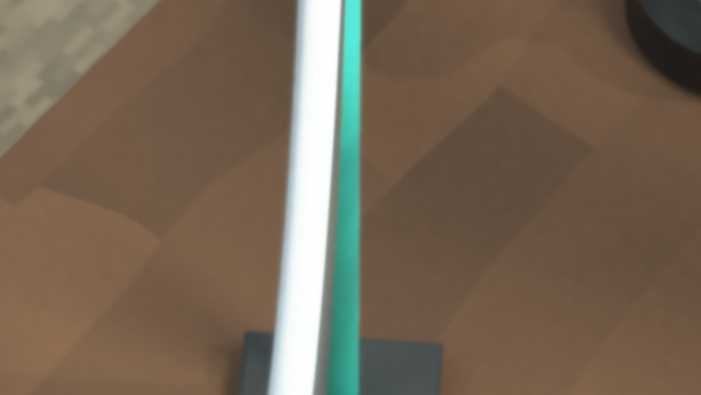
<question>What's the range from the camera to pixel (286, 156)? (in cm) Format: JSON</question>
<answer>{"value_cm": 111.2}</answer>
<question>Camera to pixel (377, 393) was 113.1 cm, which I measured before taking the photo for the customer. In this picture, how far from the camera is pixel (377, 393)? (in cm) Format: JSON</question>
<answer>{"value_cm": 113.1}</answer>
